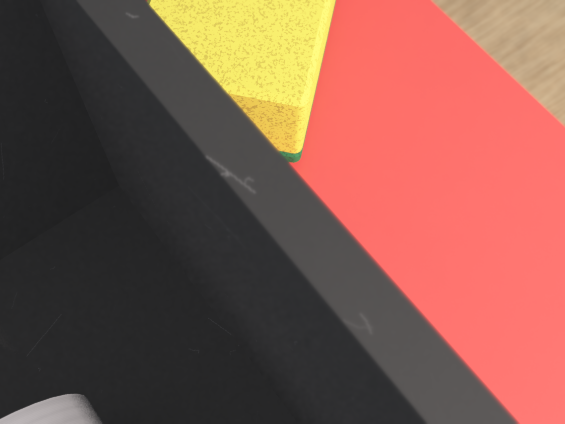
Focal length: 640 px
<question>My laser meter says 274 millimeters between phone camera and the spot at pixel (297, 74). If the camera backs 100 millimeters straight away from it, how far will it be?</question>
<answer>Going by the figure you gave, it's 374 millimeters.</answer>
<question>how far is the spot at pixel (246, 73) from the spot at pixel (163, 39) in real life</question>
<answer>128 millimeters</answer>
